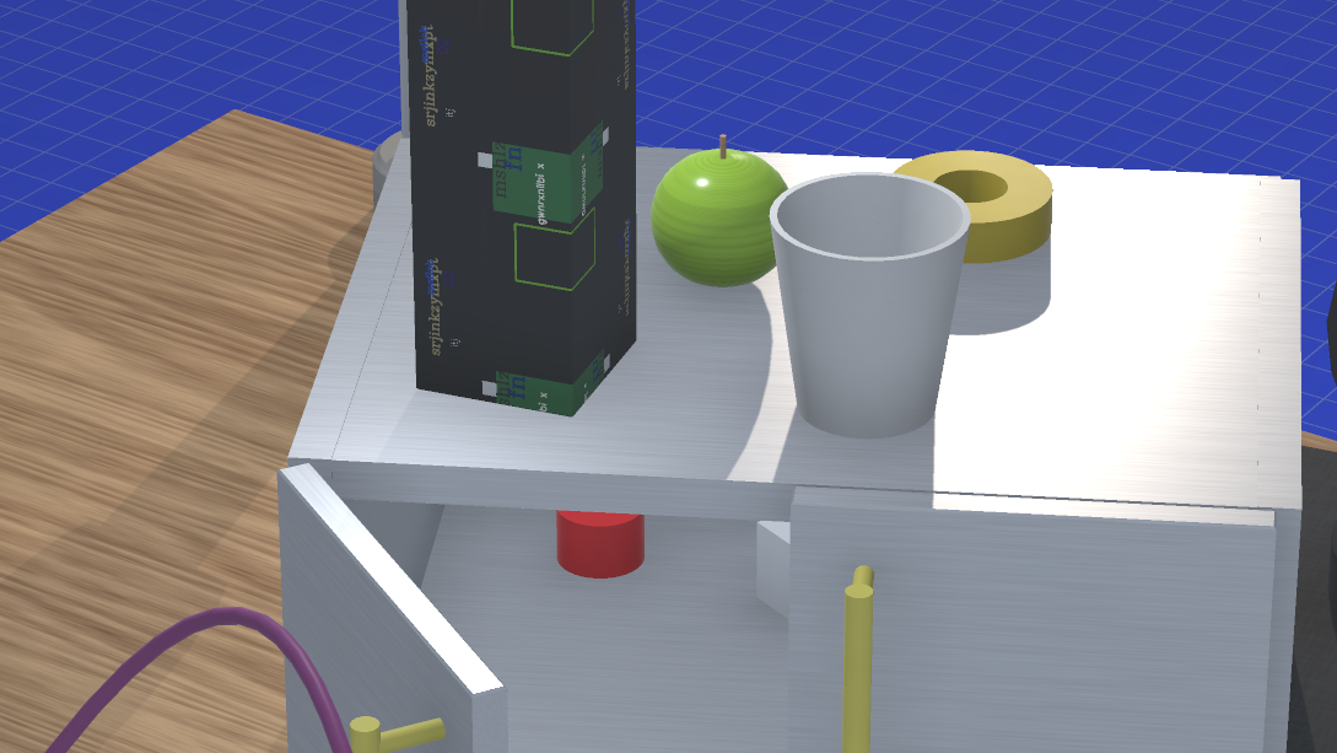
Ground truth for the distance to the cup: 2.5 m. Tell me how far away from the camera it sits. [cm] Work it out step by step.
Depth ~ 250.0 cm (given)
So the depth is 250.0 cm.
